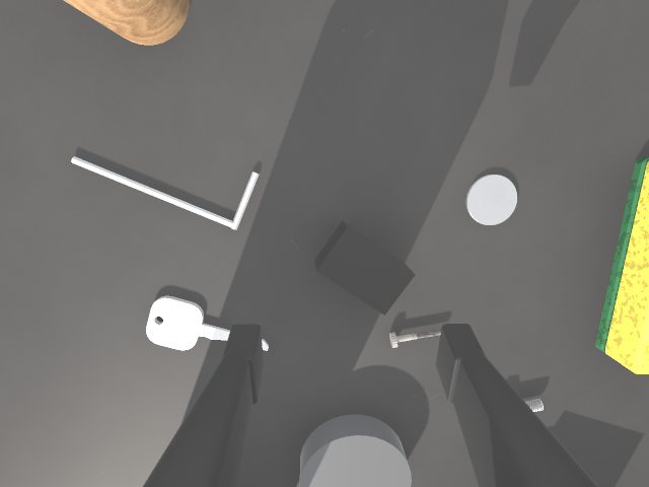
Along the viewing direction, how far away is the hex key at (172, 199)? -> around 18.5 cm
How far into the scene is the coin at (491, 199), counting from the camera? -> around 19.4 cm
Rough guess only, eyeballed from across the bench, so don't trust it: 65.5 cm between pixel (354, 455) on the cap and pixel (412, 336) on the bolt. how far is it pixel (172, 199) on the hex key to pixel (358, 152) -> around 8.5 cm
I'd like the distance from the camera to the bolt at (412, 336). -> around 20.4 cm
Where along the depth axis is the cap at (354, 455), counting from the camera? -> around 20.3 cm
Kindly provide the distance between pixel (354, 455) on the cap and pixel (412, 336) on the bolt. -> around 6.4 cm
